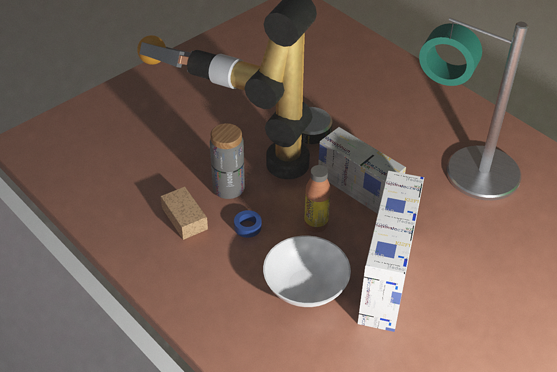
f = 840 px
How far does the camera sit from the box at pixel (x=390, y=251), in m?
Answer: 1.32
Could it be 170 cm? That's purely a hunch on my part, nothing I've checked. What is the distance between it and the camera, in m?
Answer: 1.32
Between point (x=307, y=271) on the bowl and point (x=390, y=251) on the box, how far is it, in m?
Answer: 0.21
